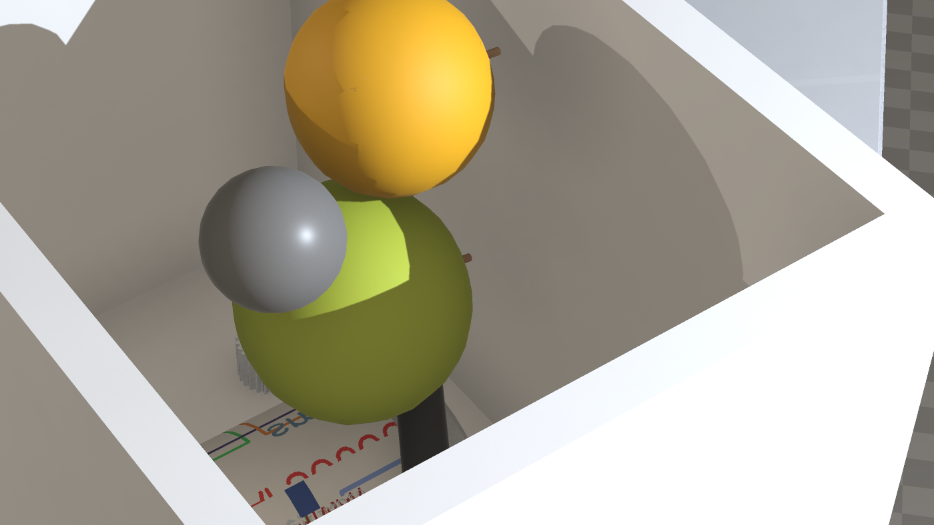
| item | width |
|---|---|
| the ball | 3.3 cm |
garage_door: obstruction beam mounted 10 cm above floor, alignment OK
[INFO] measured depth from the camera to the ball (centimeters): 47.3
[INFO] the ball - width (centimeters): 3.3
